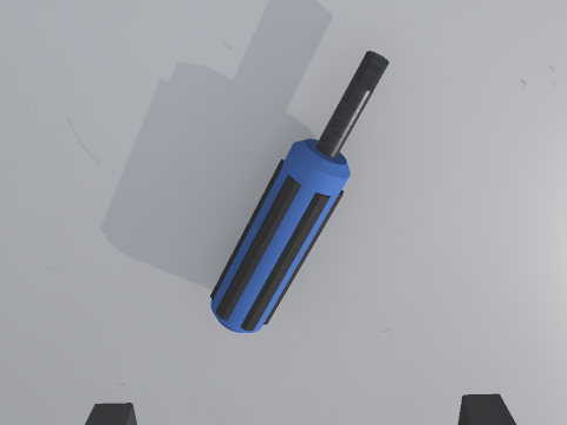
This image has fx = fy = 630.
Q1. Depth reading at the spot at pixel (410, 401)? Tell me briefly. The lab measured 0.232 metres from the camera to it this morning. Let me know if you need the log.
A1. I'll go with the given 0.232 metres.

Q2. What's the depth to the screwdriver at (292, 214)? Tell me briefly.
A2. The camera is 0.176 metres from the screwdriver at (292, 214).

